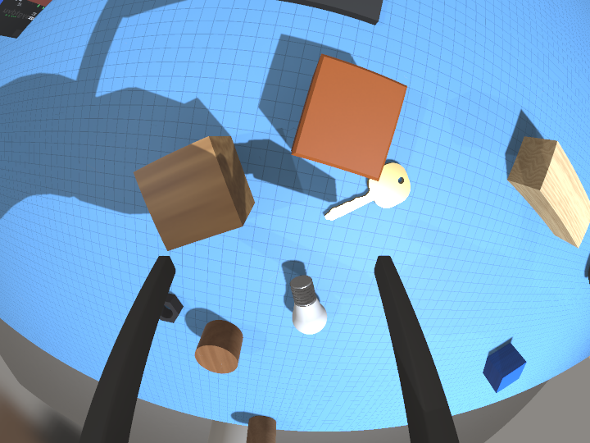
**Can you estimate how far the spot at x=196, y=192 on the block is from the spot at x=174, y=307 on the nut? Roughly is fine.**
10 centimetres

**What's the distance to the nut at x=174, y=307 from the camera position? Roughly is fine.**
16 centimetres

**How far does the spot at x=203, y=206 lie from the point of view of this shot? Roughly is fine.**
10 centimetres

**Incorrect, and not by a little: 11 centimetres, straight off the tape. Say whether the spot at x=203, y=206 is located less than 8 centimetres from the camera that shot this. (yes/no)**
no

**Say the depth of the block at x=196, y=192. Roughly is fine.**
11 centimetres

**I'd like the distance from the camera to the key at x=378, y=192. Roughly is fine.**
15 centimetres

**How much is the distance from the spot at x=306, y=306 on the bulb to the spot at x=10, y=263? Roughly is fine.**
36 centimetres

